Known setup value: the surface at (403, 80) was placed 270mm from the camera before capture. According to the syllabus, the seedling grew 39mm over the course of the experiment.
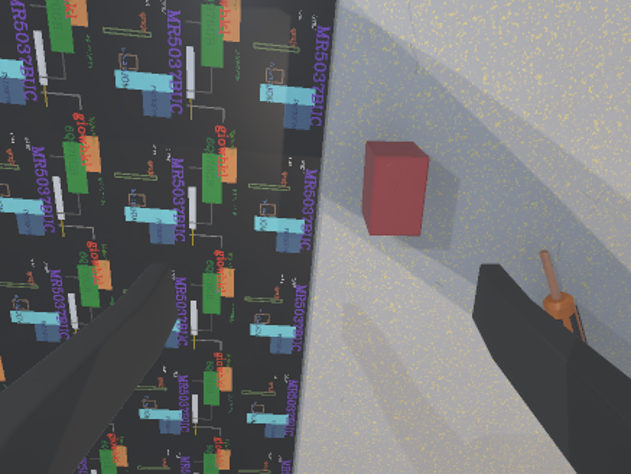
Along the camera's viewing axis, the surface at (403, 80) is 270mm out.
